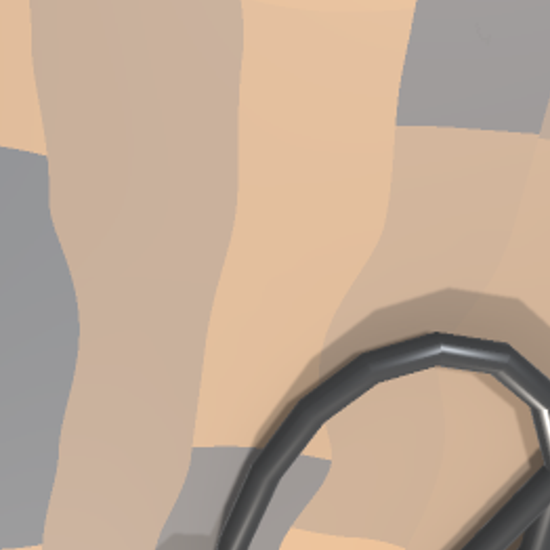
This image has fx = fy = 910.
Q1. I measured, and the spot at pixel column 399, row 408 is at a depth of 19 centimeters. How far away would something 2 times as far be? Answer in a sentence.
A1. That comes to 38 centimeters.

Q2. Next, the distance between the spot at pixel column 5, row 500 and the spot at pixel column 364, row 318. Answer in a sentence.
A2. I get 8.4 centimeters.

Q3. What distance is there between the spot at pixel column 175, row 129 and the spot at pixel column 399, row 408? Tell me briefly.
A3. 7.4 centimeters

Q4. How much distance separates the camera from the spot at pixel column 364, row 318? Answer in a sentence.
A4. The depth is 18 centimeters.

